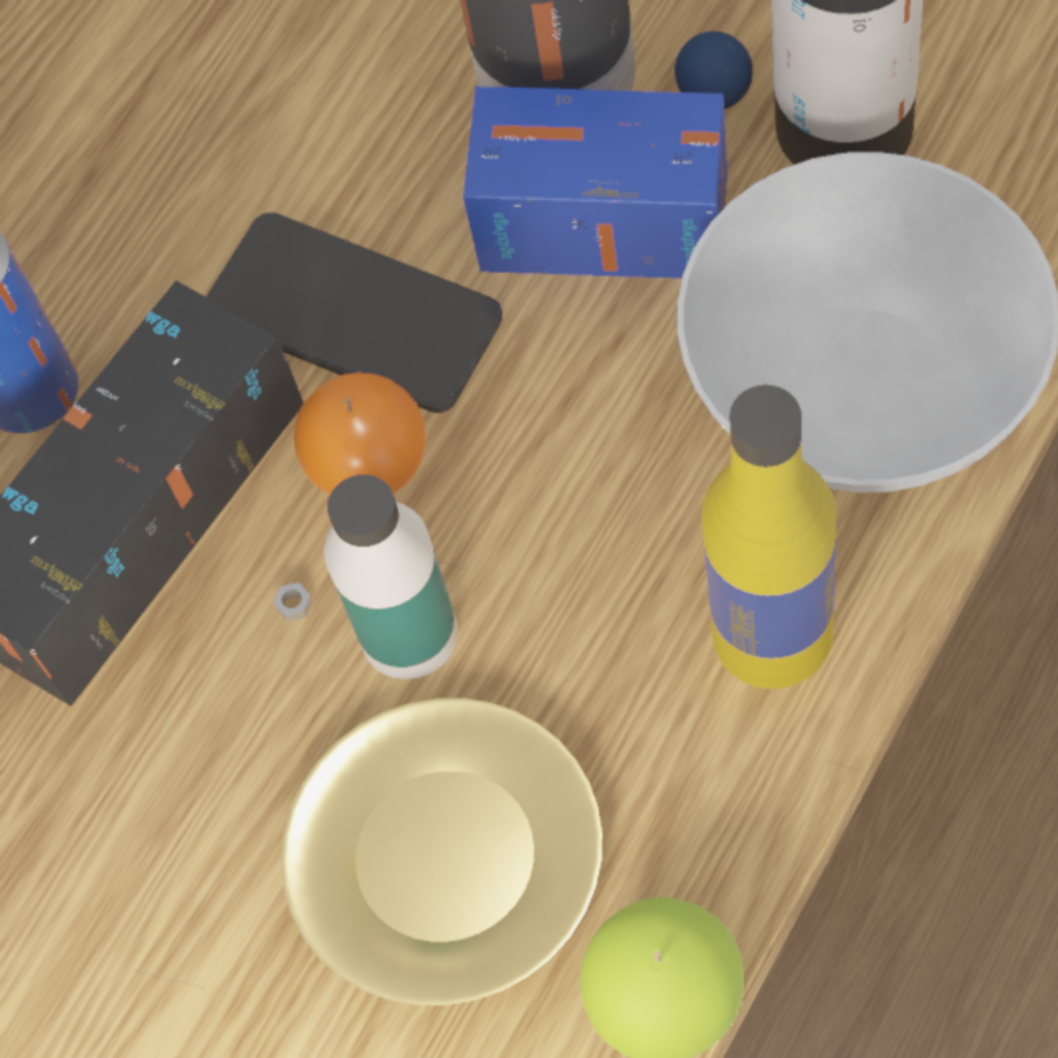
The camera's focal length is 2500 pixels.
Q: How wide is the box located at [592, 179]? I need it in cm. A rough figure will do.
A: About 13 centimeters.
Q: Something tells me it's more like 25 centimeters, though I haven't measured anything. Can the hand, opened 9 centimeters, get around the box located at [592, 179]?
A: No.
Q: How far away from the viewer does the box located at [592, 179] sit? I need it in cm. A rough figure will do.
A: About 127 centimeters.
